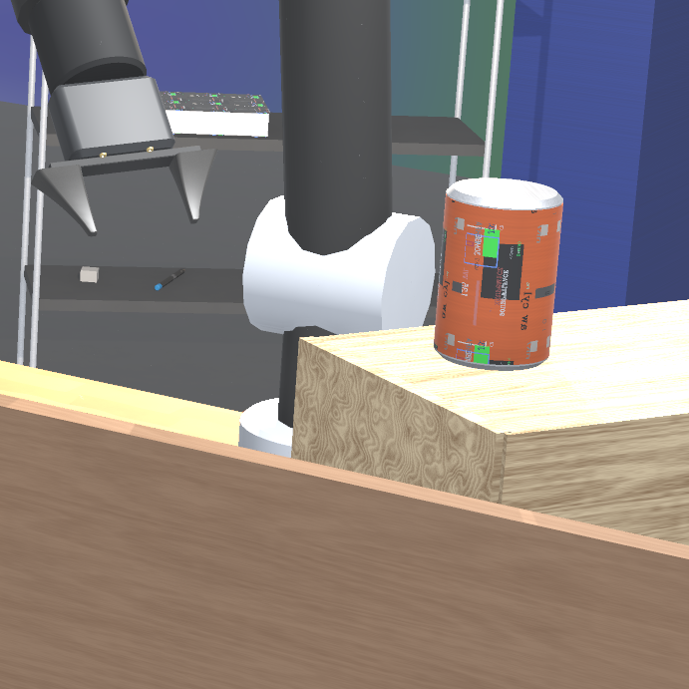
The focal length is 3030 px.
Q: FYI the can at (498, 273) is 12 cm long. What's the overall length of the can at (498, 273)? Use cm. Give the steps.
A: Real size = 12.0 cm (as stated)
No estimate is needed, so the answer is 12.0 cm.
